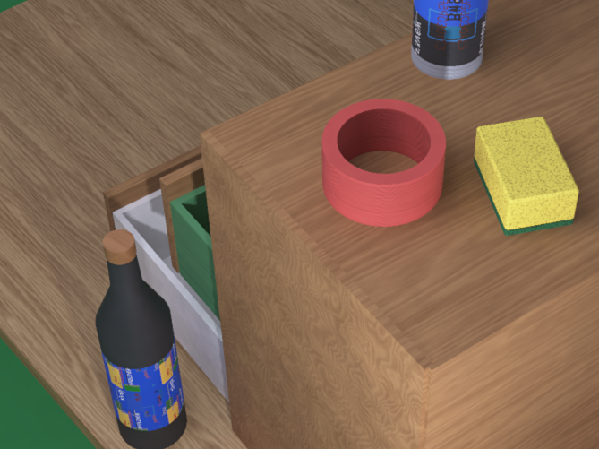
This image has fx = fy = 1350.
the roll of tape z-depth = 1138 mm
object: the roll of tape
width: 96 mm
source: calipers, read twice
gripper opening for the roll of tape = 96 mm
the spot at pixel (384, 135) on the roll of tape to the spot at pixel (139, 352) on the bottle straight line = 375 mm
